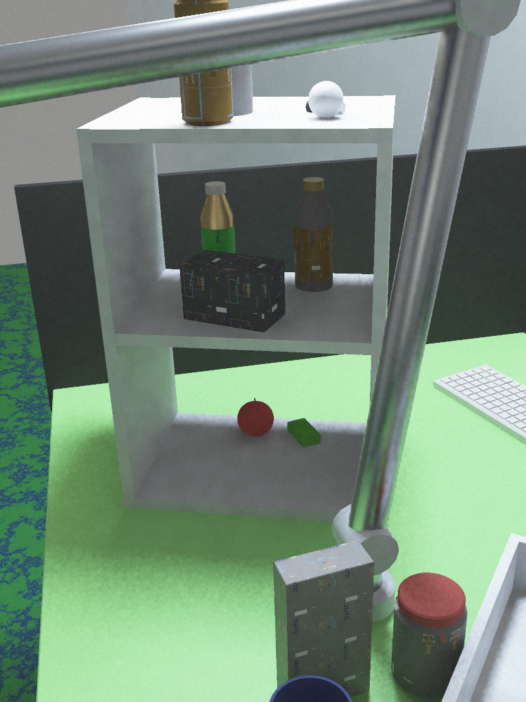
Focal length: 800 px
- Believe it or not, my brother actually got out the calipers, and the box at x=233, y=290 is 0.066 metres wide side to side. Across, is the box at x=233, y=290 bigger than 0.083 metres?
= No
